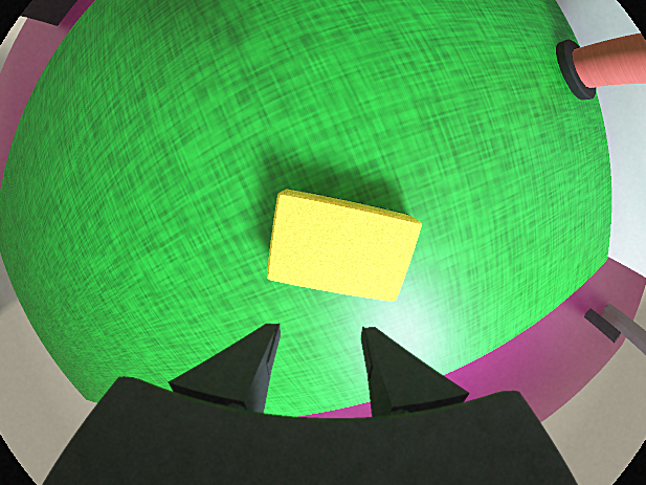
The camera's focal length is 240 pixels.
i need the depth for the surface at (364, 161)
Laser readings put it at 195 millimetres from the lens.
195 millimetres

